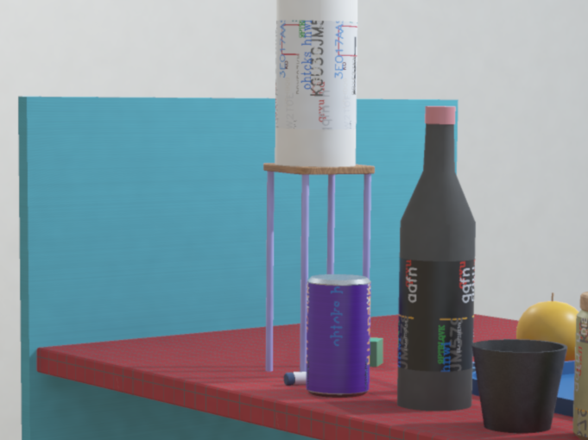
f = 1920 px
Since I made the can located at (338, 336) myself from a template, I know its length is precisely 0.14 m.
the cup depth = 1.98 m.
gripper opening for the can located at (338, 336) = 0.07 m.
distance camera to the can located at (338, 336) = 2.18 m.
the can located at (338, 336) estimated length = 0.14 m.
